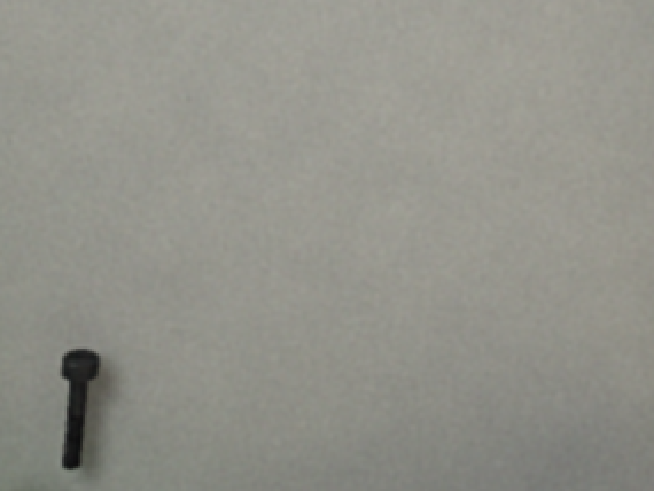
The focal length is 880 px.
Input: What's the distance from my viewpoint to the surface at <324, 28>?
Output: Around 12.8 centimetres
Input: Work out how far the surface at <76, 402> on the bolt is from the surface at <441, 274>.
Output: Around 6.1 centimetres
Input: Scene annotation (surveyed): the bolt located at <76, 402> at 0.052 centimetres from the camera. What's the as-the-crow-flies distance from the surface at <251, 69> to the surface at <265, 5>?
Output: Around 1 centimetre
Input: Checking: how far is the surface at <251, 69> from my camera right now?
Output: Around 13.1 centimetres
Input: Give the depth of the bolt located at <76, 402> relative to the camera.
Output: That 0.052 centimetres doesn't fit this picture. I'd estimate 14.7 centimetres.
